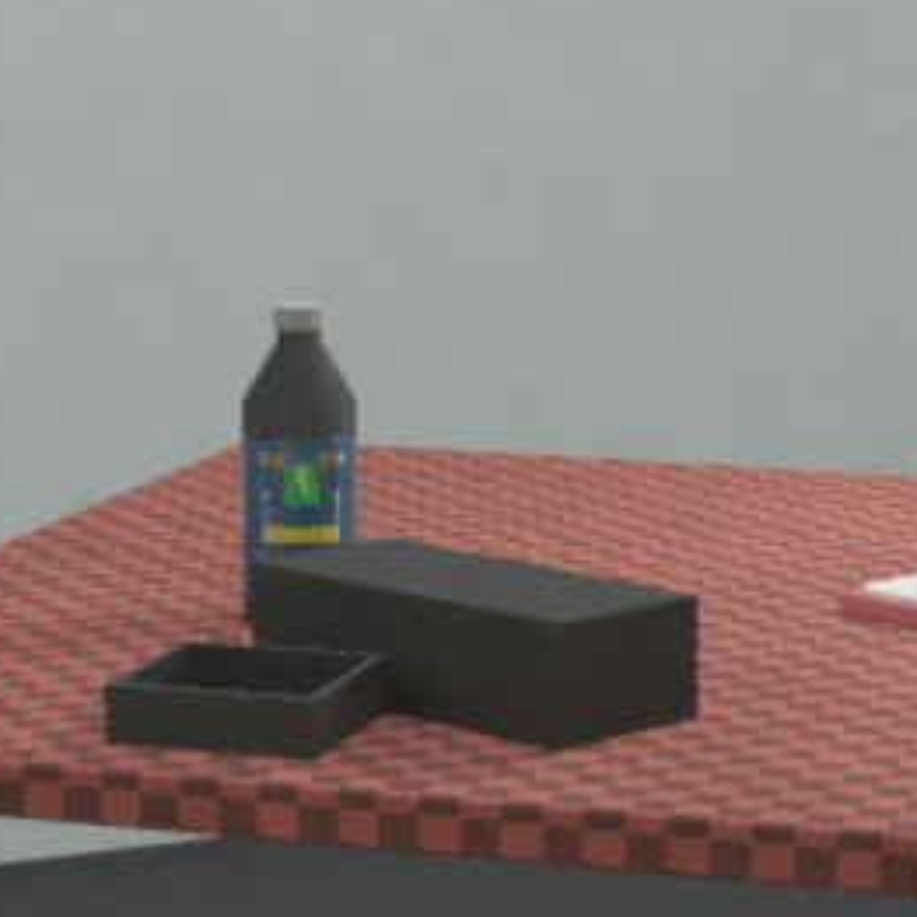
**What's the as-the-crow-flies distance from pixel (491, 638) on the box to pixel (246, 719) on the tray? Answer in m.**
0.14 m

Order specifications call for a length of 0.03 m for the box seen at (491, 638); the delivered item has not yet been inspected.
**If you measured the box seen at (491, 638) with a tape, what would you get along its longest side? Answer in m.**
0.26 m

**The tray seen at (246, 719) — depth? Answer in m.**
2.05 m

